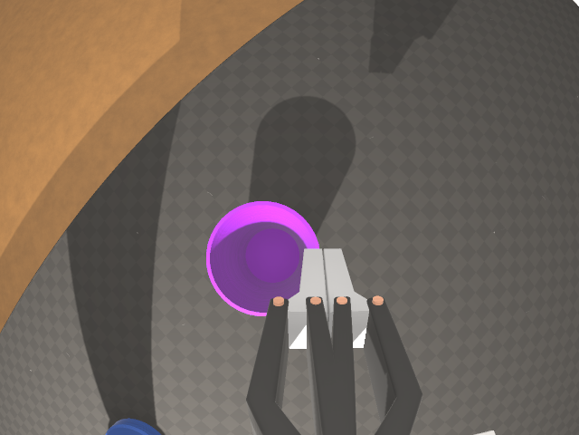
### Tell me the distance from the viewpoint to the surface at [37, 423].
12.5 inches

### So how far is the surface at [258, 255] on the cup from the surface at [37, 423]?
17.7 inches

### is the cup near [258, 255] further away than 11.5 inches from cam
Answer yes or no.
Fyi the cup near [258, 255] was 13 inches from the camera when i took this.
yes

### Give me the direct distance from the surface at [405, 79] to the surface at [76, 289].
18.8 inches

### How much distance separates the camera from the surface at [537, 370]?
12.1 inches

